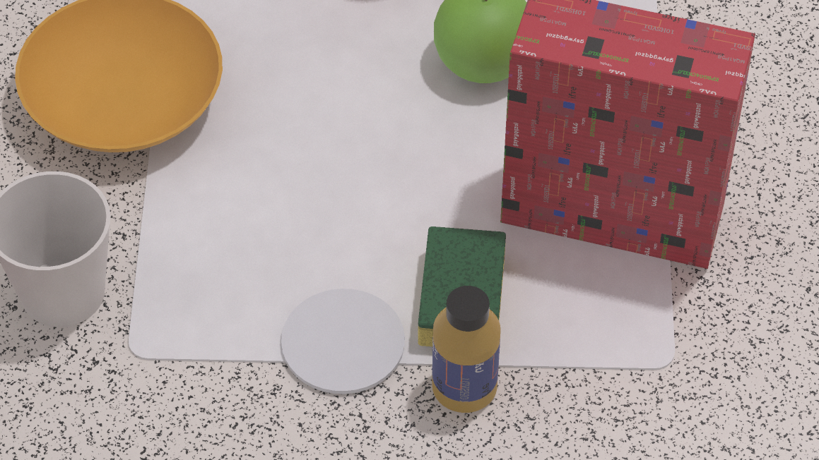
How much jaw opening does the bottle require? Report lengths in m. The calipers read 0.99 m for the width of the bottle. It looks closer to 0.05 m, so I'd double-check that 0.99 m.
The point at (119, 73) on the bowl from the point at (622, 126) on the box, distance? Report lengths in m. Roughly 0.44 m
